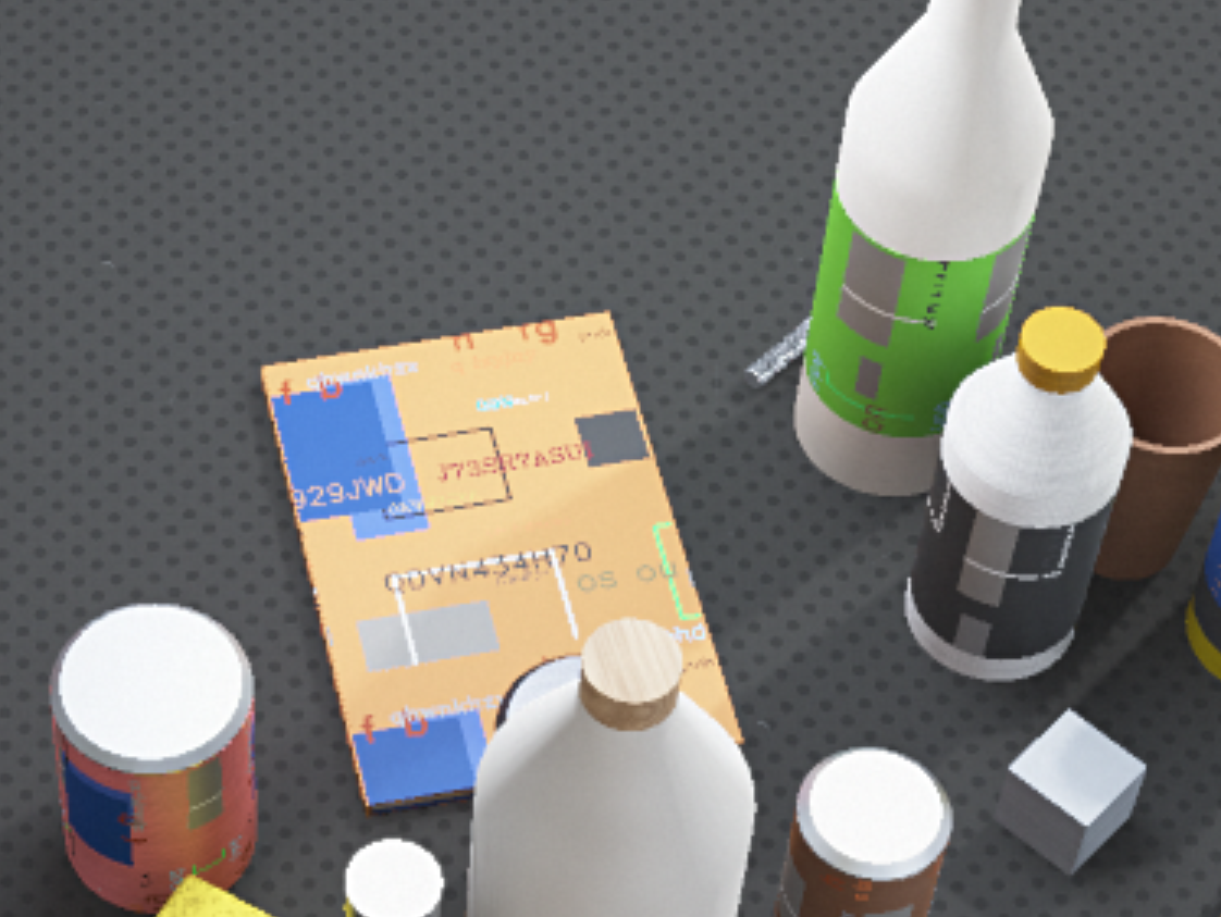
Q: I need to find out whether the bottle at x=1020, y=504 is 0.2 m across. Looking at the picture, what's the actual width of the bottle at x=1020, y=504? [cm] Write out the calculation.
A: Distance from the camera ≈ 138.2 cm
Edge pixels: (934, 470), (1108, 514)
Apparent size = √((1108 − 934)² + (514 − 470)²) = 179 px
Focal length ≈ 3690 px
Real size = distance from the camera × apparent size / focal length = 138.2 × 179 / 3690 = 6.7 cm
